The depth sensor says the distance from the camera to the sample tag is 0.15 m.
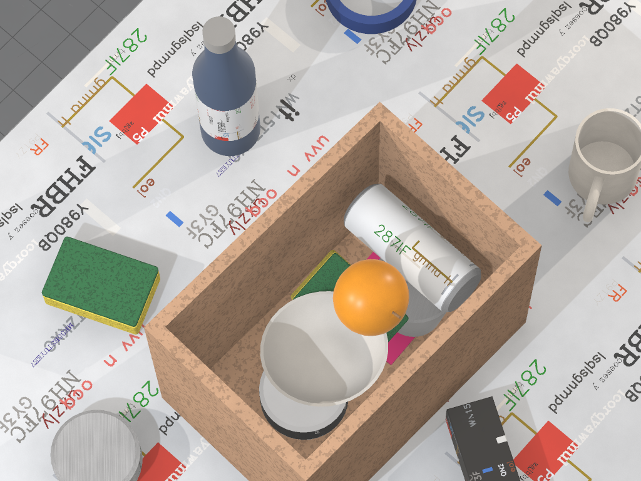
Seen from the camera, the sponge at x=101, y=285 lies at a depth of 2.39 m.
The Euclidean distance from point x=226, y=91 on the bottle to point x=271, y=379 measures 0.29 m.
